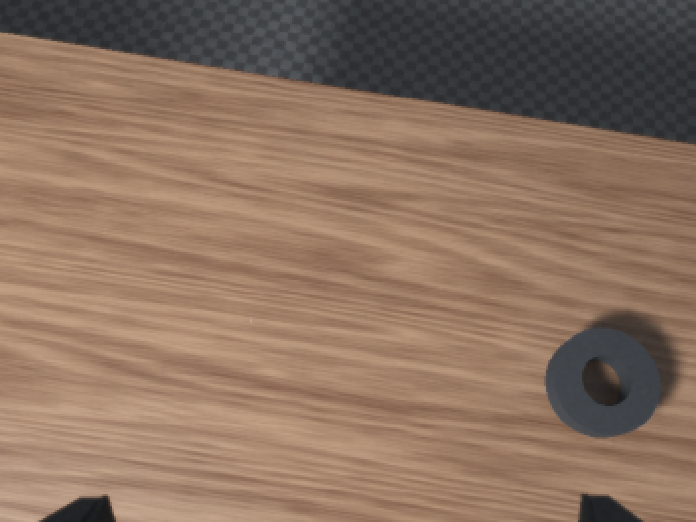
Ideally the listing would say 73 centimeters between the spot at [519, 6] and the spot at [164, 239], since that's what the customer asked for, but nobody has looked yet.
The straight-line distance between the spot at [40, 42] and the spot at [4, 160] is 9.9 centimeters.
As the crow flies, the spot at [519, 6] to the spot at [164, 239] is 113.6 centimeters.
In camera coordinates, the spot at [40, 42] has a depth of 51.5 centimeters.
